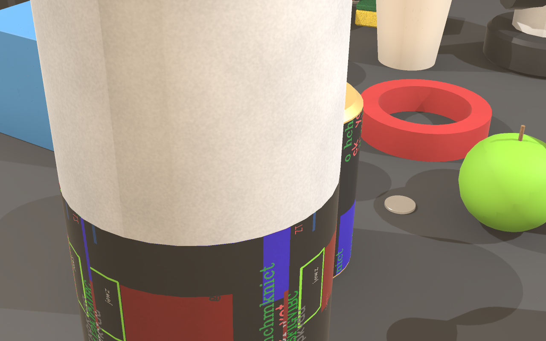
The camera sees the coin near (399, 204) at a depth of 49 cm.
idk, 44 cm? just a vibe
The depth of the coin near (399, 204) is 49 cm.
